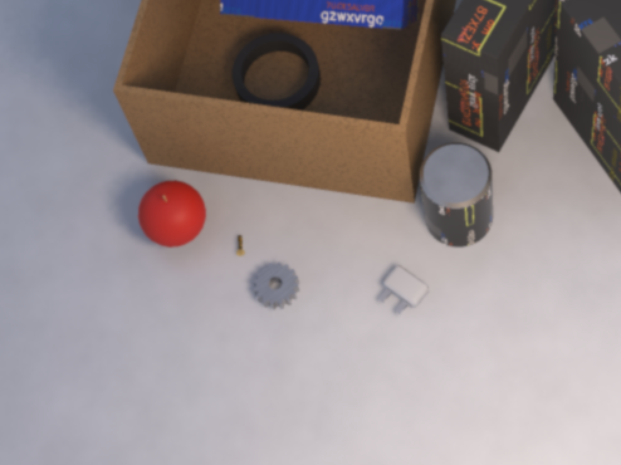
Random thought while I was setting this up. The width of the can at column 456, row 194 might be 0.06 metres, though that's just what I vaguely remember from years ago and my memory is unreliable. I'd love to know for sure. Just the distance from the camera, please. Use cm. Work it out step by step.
Physical size ≈ 7.1 cm
Endpoints: (421, 194), (492, 194)
Size in the image = 492 − 421 = 71 px
Focal length ≈ 1550 px
Depth = focal length × physical size ÷ size in the image = 1550 × 7.1 ÷ 71 = 155.0 cm
